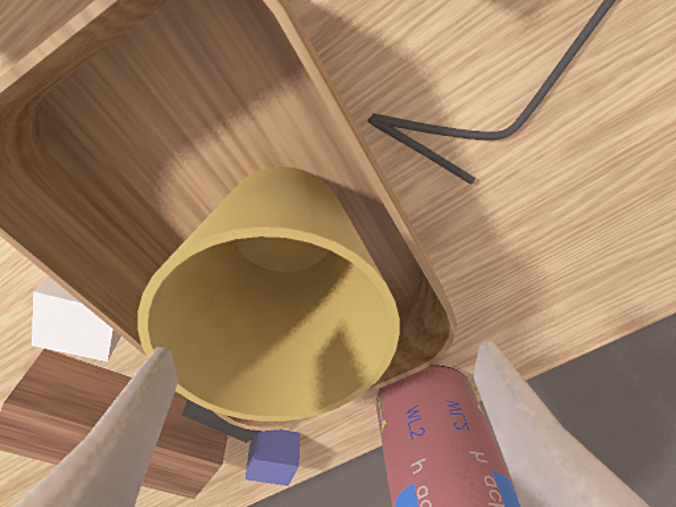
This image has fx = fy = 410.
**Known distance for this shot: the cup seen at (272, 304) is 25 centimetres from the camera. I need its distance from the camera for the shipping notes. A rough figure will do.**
25 centimetres

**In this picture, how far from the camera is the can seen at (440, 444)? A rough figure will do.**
28 centimetres

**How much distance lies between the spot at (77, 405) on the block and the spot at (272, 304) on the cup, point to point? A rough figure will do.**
17 centimetres

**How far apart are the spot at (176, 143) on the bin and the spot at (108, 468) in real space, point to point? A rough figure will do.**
17 centimetres

